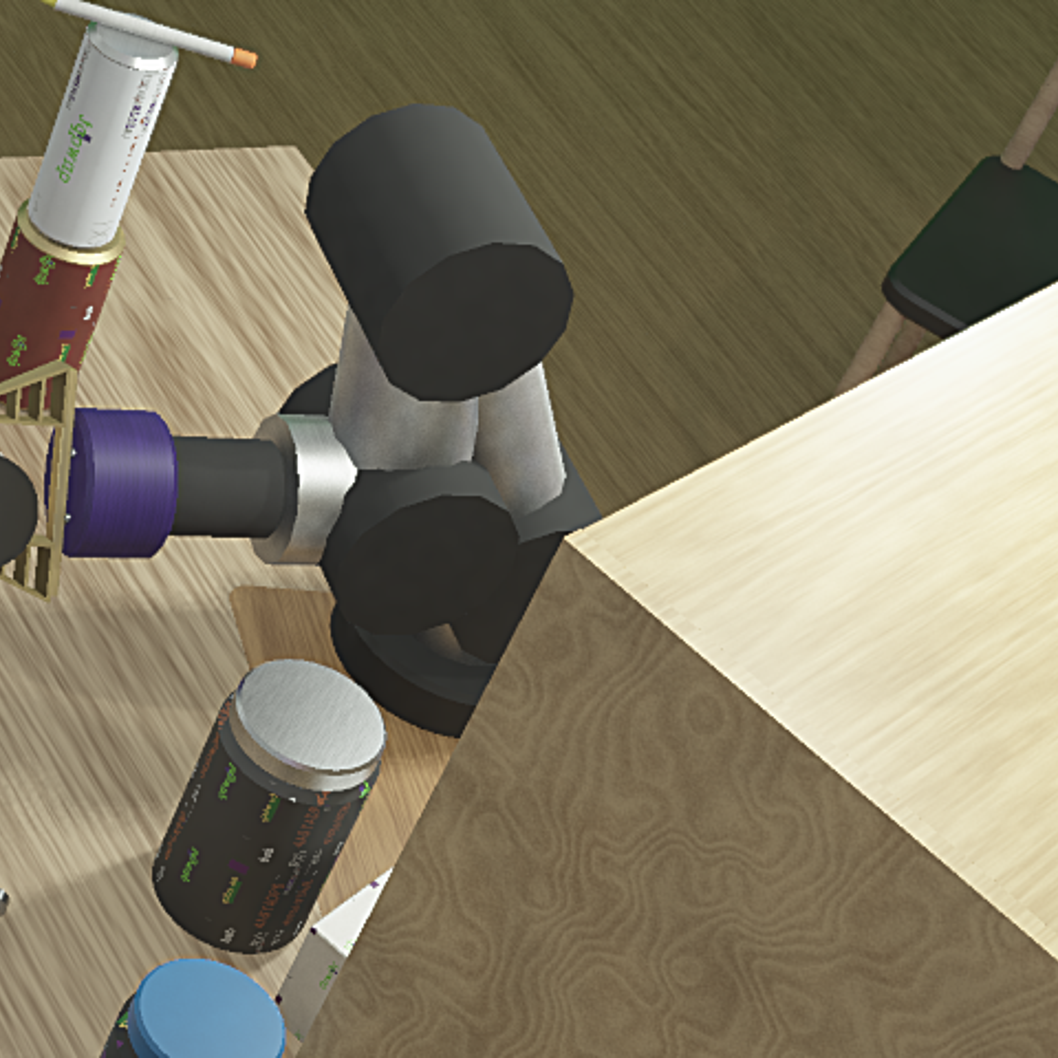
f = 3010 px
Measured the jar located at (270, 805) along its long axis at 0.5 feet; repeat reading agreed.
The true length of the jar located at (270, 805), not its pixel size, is 0.5 feet.
